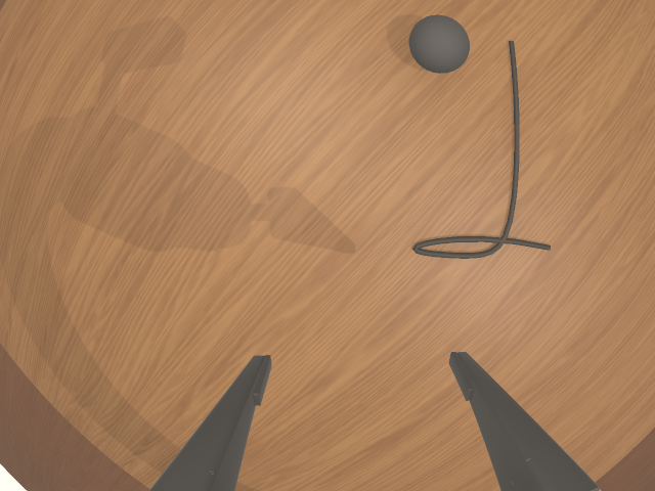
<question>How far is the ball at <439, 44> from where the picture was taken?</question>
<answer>16.3 cm</answer>
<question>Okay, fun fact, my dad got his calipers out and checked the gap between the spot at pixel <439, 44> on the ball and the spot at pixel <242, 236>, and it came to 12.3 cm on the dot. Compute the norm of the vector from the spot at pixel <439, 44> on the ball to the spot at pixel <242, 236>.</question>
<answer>12.3 cm</answer>
